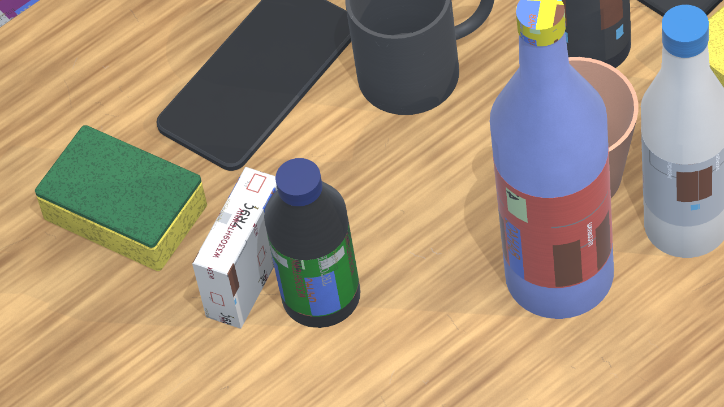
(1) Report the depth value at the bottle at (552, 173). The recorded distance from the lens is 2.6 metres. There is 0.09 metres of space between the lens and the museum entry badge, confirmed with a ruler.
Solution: 2.6 metres, as you mentioned.
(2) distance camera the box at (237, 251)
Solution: It's 2.76 metres away.
